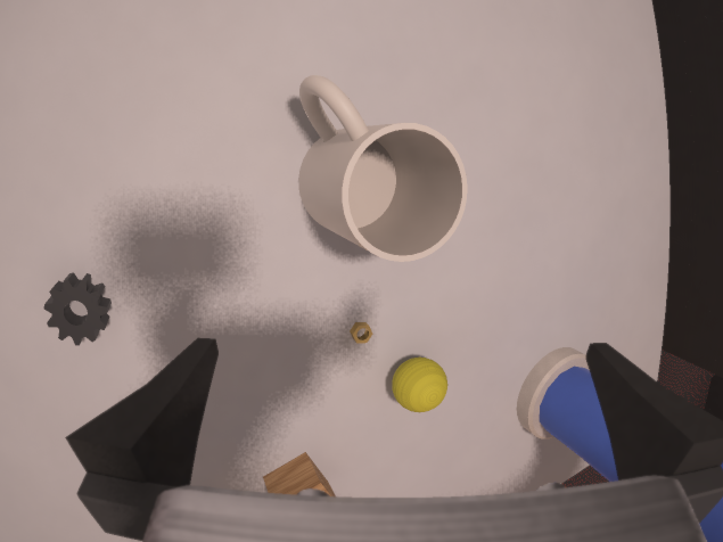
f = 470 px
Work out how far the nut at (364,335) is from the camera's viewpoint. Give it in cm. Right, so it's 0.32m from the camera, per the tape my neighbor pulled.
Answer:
32 cm
